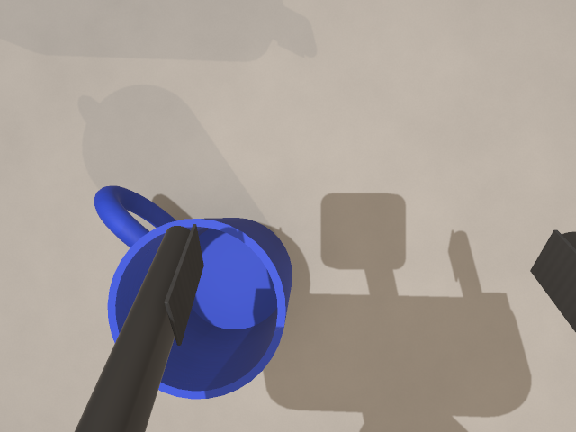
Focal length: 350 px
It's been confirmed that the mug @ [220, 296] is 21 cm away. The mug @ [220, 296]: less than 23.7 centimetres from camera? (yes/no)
Yes
